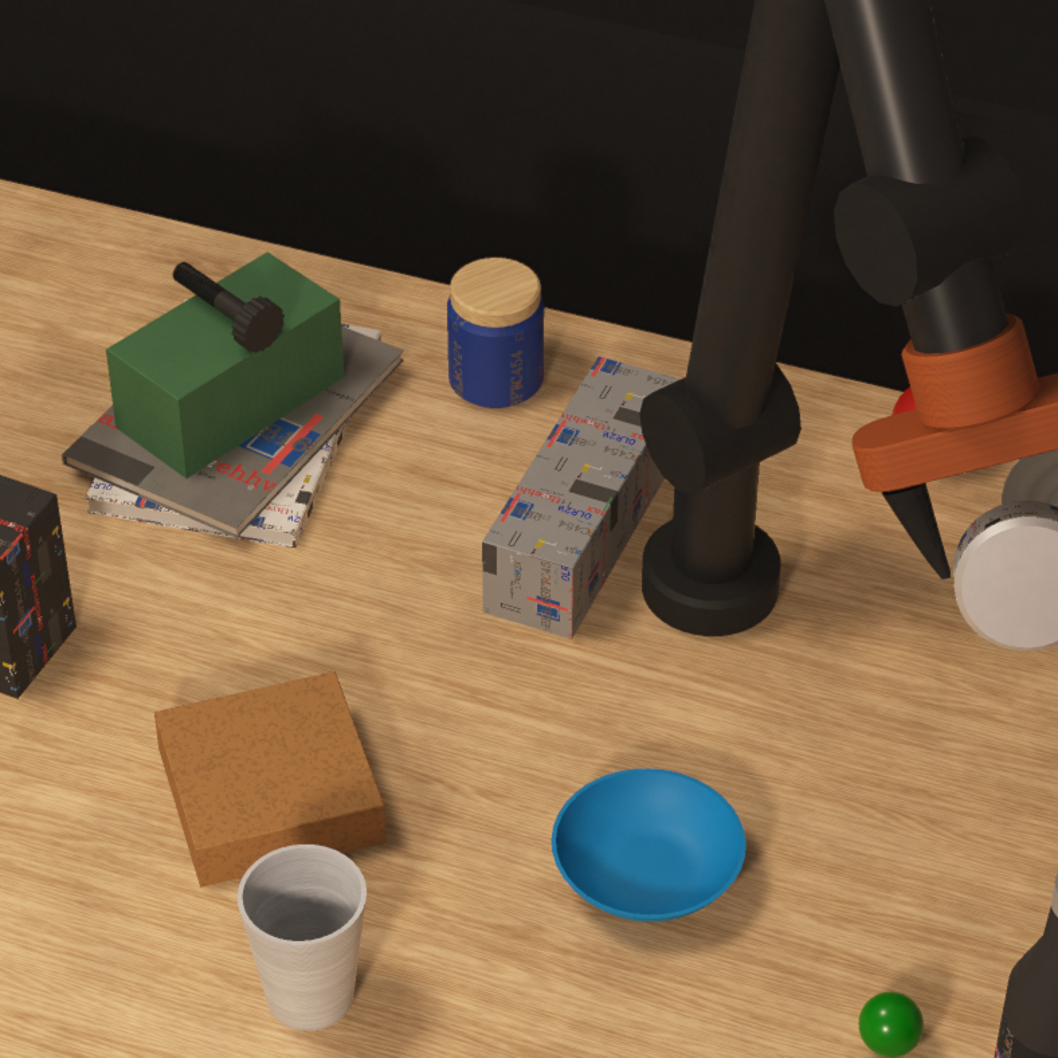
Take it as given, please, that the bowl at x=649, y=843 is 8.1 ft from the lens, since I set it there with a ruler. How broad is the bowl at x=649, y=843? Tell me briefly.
0.5 ft

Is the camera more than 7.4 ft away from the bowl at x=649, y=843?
yes

